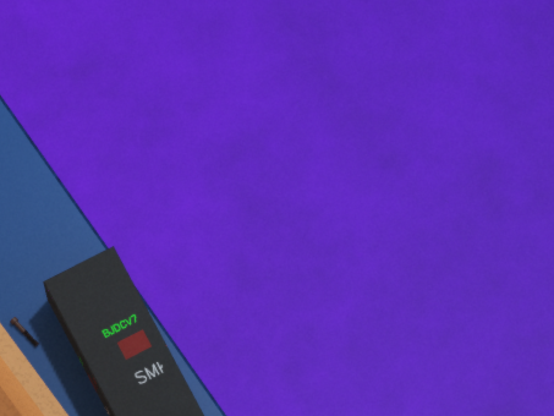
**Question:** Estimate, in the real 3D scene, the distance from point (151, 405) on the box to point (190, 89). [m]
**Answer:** approximately 0.99 m

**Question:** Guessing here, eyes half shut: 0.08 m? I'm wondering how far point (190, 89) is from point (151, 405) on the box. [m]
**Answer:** approximately 0.99 m

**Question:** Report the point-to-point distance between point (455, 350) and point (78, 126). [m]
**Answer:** approximately 0.33 m

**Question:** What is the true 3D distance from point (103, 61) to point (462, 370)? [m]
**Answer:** approximately 0.36 m

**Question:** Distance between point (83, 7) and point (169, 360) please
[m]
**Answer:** approximately 1.01 m

